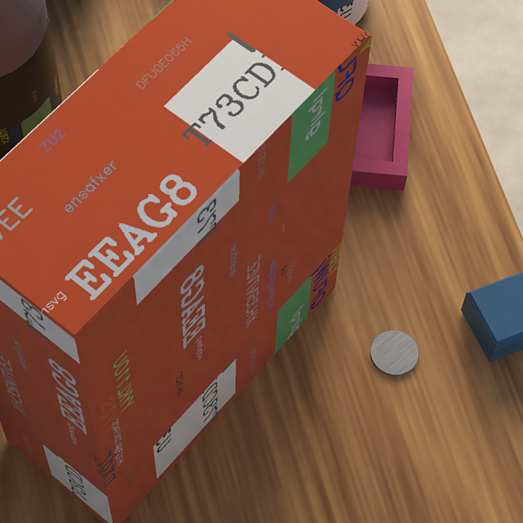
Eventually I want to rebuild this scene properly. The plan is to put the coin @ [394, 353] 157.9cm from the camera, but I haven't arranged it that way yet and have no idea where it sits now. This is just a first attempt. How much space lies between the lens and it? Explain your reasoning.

Real span ≈ 2.2 cm
Opposite edges: (369, 353), (418, 353)
Span in the image = 418 - 369 = 49 px
Focal length ≈ 1480 px
Depth = focal length · real span / span in the image = 1480 · 2.2 / 49 = 66.4 cm
